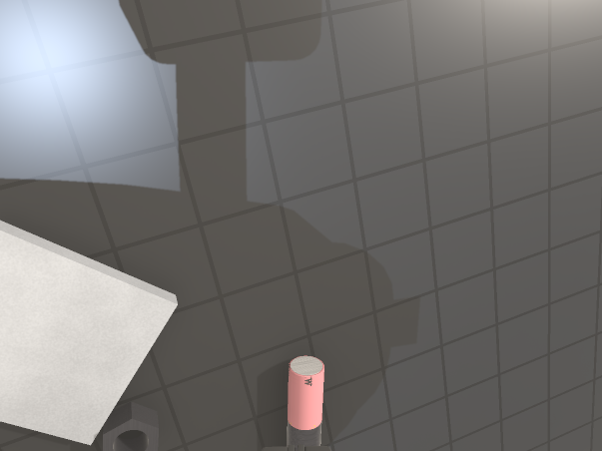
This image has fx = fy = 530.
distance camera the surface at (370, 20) approximately 0.181 m
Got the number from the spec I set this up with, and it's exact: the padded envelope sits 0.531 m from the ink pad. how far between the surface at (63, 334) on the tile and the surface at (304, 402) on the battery approximately 0.093 m
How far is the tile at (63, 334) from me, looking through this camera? approximately 0.176 m
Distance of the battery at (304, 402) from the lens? approximately 0.209 m
